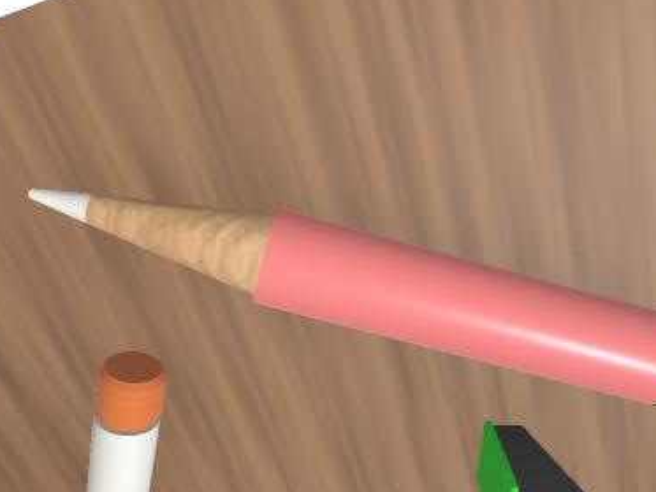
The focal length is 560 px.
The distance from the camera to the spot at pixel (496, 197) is 3.5 inches.
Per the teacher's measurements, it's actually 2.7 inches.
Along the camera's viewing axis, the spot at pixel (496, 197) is 2.7 inches out.
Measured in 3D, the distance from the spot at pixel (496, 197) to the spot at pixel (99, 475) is 2.5 inches.
